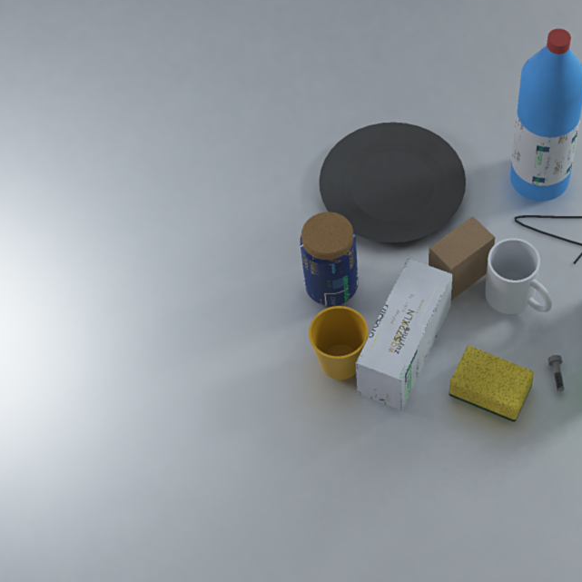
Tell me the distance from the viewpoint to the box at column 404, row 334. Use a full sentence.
The distance from the camera to the box at column 404, row 334 is 183 cm.
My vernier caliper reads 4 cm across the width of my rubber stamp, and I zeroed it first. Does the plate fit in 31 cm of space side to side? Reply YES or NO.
YES
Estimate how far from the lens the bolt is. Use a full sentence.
The range from the camera to the bolt is 189 cm.
